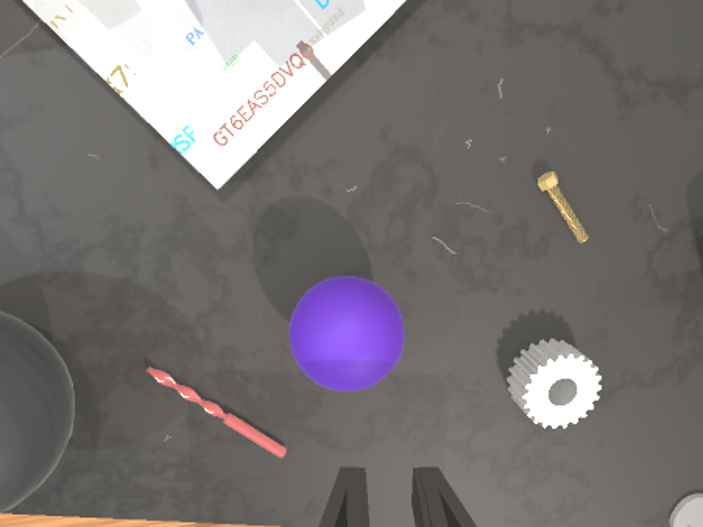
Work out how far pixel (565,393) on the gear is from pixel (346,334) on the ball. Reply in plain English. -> They're about 10.7 centimeters apart.
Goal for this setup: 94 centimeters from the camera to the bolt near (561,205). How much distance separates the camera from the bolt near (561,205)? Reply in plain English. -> Maybe 22.8 centimeters.
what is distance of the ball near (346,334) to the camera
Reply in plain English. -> The depth is 19 centimeters.
